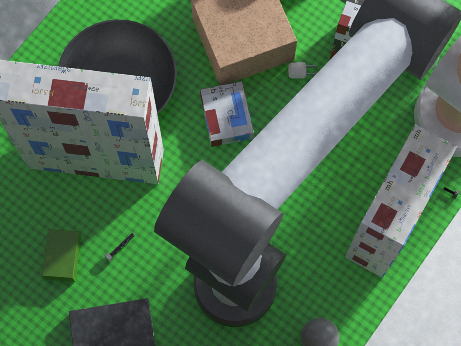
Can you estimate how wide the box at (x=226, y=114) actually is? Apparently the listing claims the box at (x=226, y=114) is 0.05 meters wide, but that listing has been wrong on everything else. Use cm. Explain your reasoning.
Depth: about 165.1 cm
Edge pixels: (205, 118), (248, 109)
Apparent size = sqrt((248 - 205)^2 + (118 - 109)^2) = 44 px
Focal length: about 1070 px
Actual size = depth * apparent size / focal length = 165.1 * 44 / 1070 = 6.8 cm
